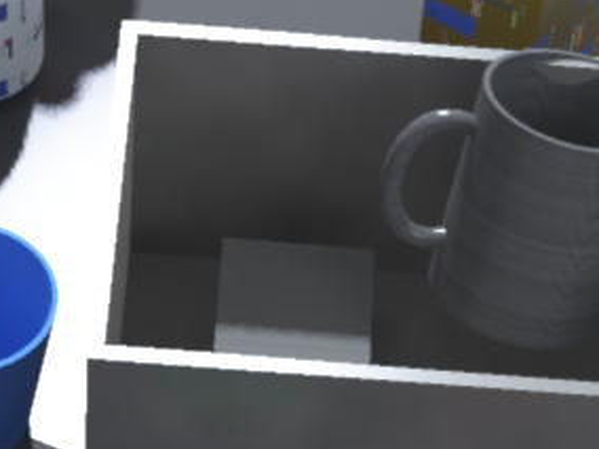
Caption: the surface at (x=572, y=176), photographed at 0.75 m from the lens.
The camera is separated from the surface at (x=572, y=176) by 0.75 m.
